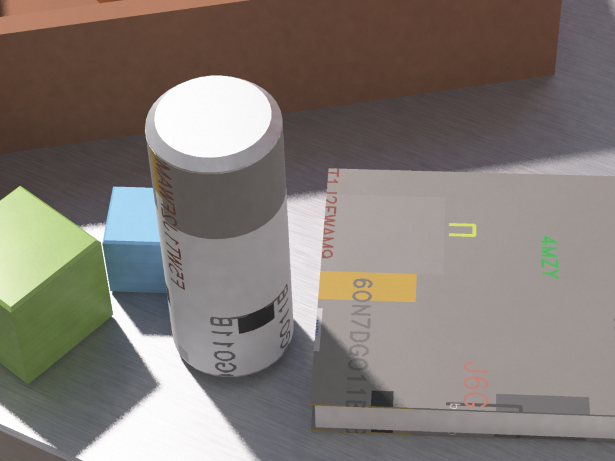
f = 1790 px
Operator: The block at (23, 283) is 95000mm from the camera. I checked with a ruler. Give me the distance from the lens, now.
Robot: I think there's been a mix-up: it looks like 741mm, not 95000mm.
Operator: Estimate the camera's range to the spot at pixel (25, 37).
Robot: about 814mm
